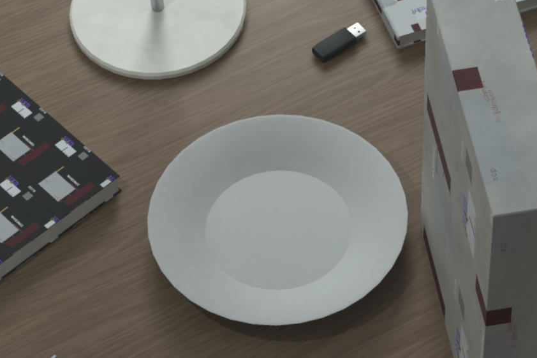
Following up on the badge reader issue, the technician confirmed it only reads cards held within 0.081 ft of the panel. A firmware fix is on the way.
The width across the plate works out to 0.6 ft.
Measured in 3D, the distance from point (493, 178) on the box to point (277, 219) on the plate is 1.2 ft.
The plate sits 5.1 ft from the camera.
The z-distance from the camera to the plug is 5.5 ft.
